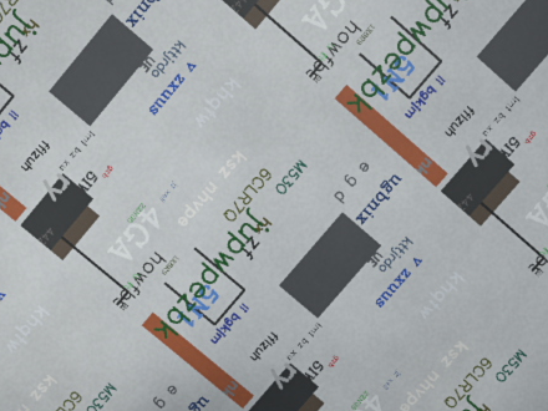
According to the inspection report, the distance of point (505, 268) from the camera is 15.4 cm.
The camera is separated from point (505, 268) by 15.4 cm.
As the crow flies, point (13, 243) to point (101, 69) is 5 cm.
